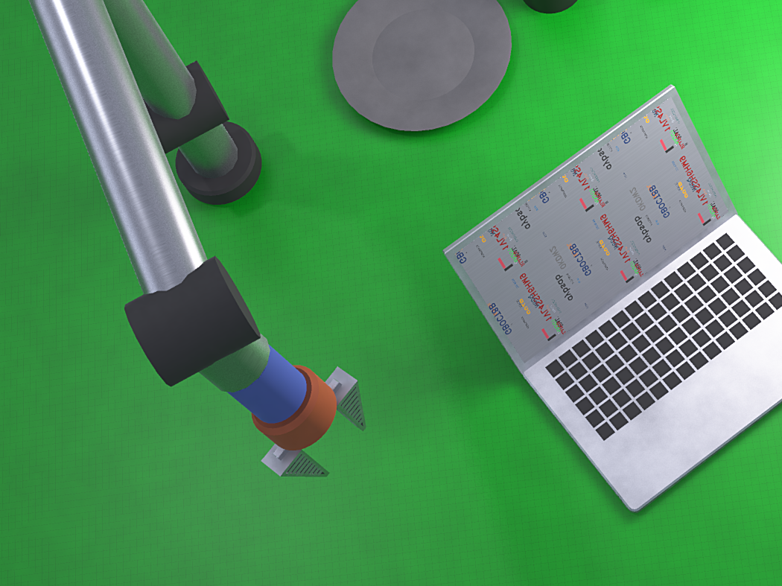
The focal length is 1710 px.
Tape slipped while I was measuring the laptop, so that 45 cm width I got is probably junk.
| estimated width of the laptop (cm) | 31 |
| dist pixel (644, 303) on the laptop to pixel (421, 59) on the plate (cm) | 44 |
